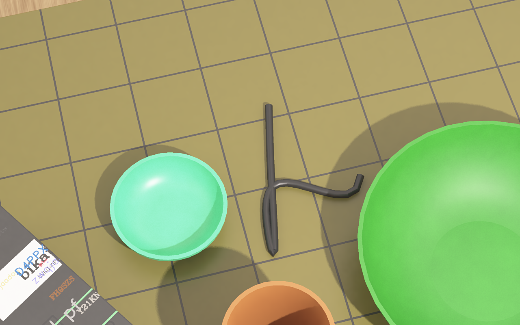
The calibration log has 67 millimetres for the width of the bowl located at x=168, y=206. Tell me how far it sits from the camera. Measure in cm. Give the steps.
Actual size ≈ 6.7 cm (given)
Endpoints: (110, 206), (227, 206)
Size in pixels = 227 - 110 = 117 px
Focal length ≈ 1090 px
Depth = focal length × actual size / size in pixels = 1090 × 6.7 / 117 = 62.4 cm
